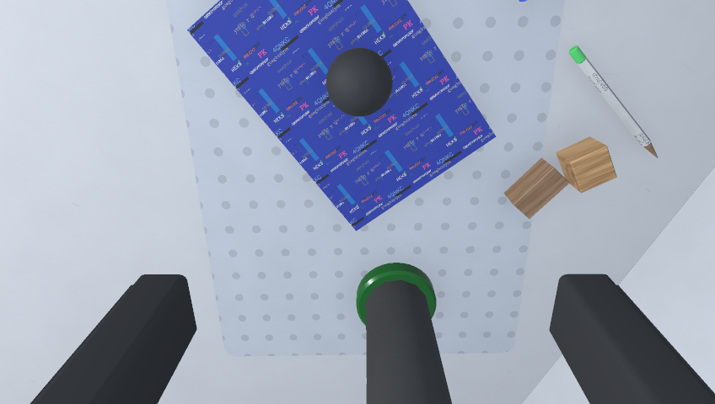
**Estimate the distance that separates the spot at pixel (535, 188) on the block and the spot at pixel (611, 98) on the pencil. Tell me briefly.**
About 10.9 centimeters apart.

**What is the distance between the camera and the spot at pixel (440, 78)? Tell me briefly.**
The camera is 41 centimeters from the spot at pixel (440, 78).

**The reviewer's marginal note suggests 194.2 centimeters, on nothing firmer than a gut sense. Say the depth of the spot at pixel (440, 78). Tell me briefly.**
The spot at pixel (440, 78) sits about 41 centimeters away.

